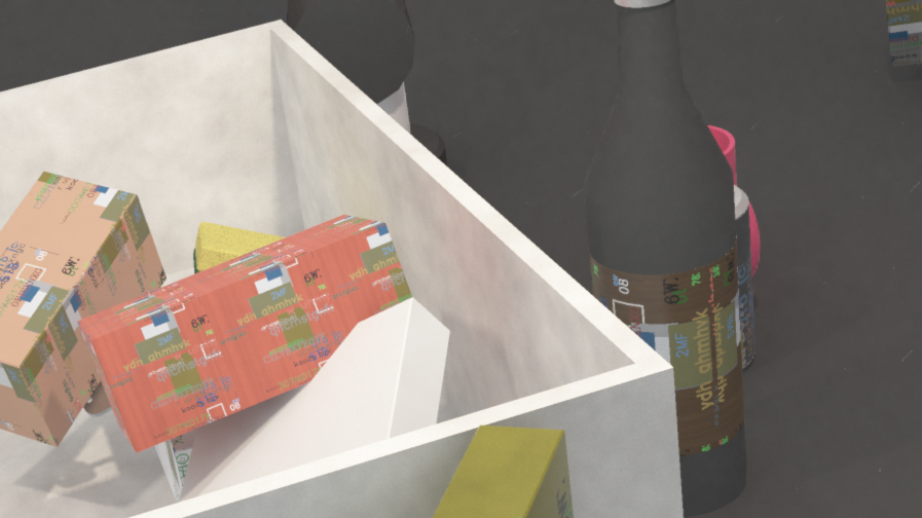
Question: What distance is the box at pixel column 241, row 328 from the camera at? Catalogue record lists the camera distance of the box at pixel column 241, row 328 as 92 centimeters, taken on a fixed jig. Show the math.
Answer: Distance: about 92.0 cm (as stated)
No estimate is needed, so the answer is 92.0 cm.
